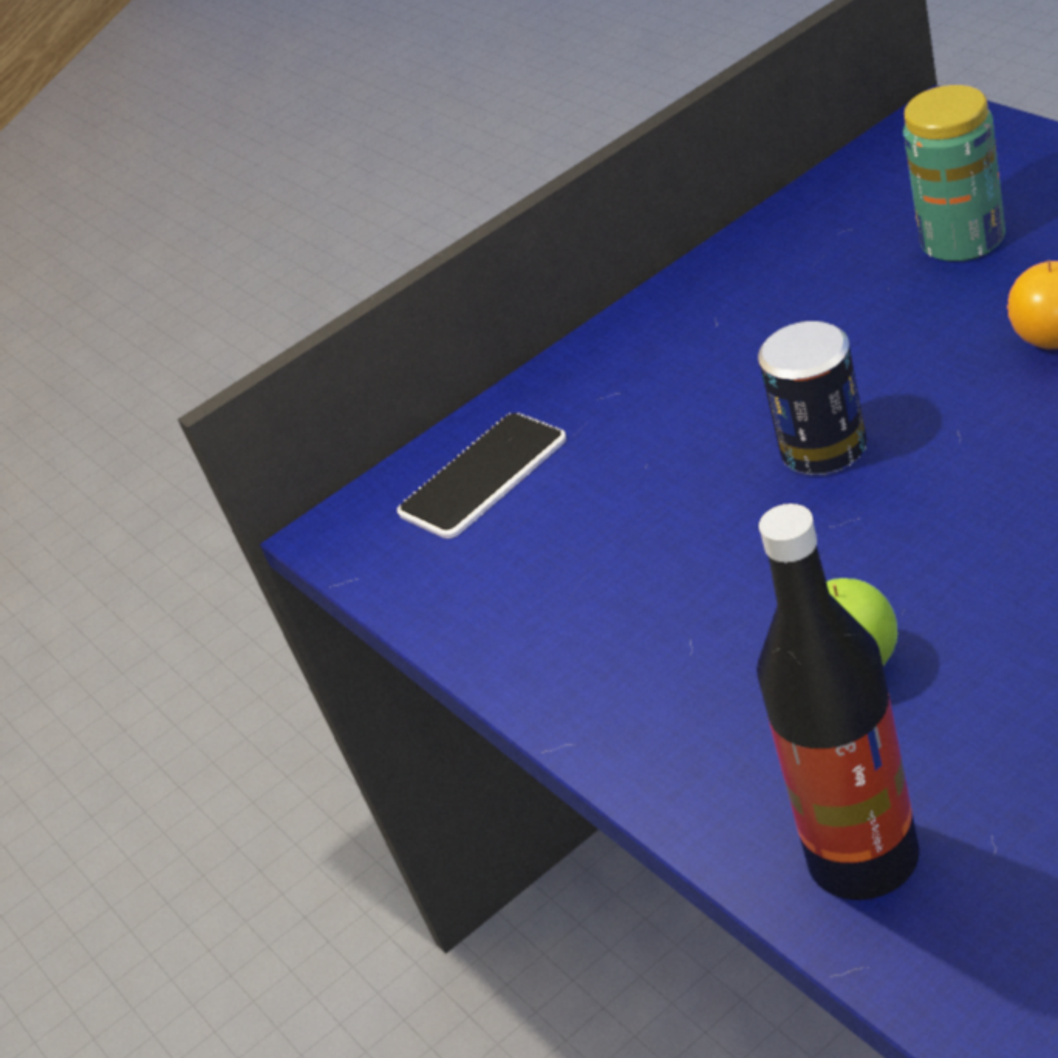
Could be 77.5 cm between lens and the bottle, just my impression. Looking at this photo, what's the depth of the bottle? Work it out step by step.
Actual size ≈ 7.5 cm
Edge pixels: (767, 717), (887, 687)
Size in the image = √((887 - 767)² + (717 - 687)²) = 124 px
Focal length ≈ 1840 px
Distance from the camera = focal length · actual size / size in the image = 1840 · 7.5 / 124 = 111.3 cm
